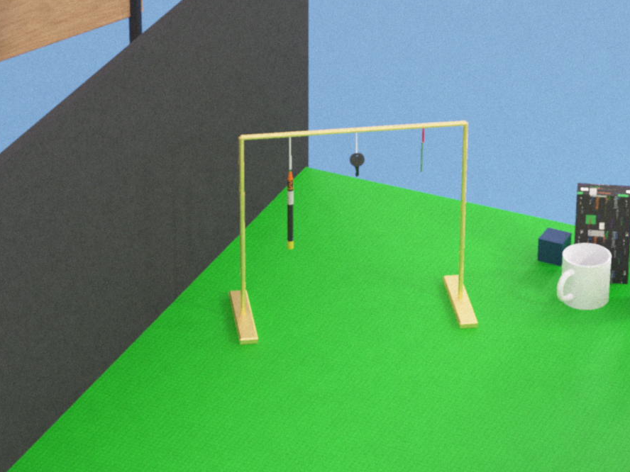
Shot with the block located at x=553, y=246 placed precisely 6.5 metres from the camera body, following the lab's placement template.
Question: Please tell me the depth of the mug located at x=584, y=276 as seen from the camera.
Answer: 6.31 metres.

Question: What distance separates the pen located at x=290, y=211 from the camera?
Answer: 6.18 metres.

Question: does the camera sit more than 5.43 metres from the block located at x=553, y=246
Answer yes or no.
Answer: Yes.

